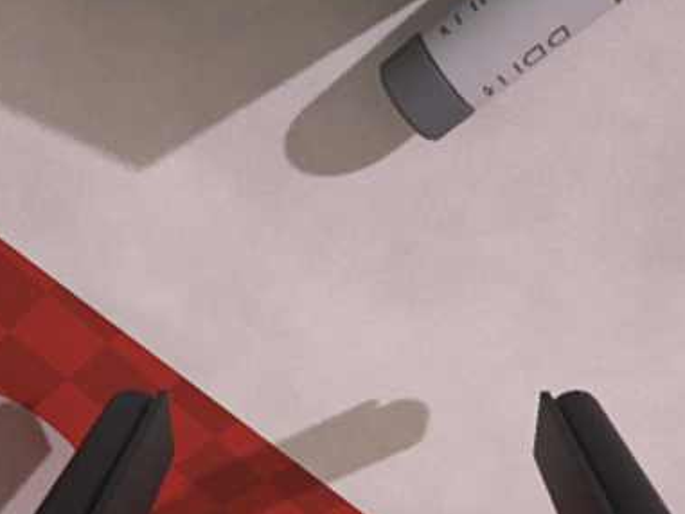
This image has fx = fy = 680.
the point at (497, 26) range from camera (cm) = 11.5
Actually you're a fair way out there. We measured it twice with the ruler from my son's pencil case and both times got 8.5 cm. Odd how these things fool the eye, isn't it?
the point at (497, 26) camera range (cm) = 8.5
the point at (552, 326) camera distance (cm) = 11.7
